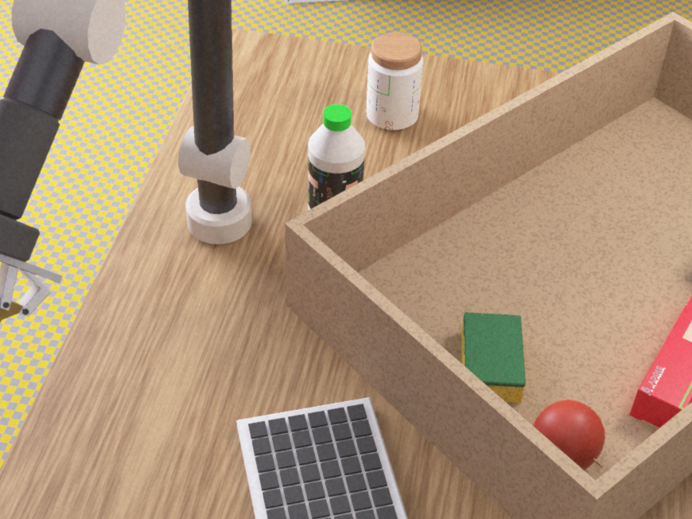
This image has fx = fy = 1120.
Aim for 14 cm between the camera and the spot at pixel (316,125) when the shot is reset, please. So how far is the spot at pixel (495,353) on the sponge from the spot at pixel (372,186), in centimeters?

20.7cm

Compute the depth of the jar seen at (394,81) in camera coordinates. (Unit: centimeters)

132.7cm

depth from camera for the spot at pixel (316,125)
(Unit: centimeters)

139.1cm

